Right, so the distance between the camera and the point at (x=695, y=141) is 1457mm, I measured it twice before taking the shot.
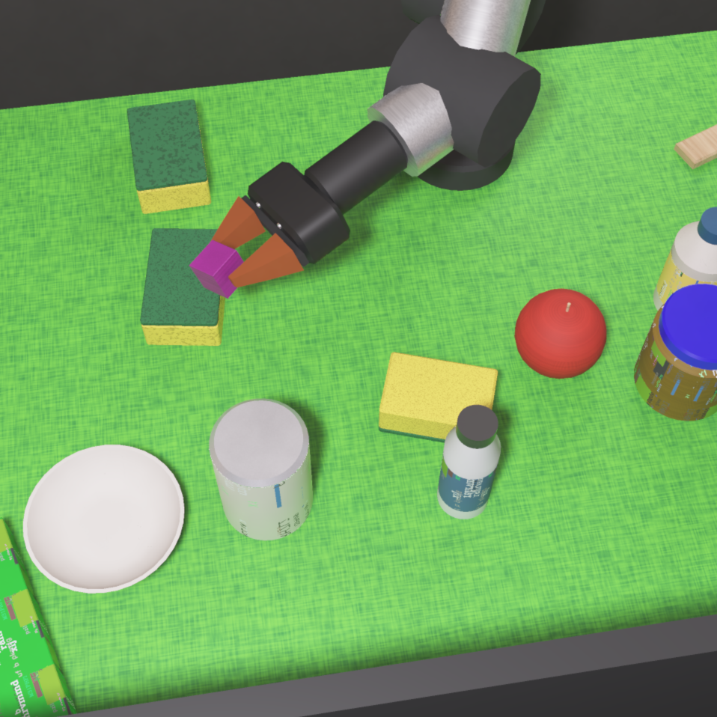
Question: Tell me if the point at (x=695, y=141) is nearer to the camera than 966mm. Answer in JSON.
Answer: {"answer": false}

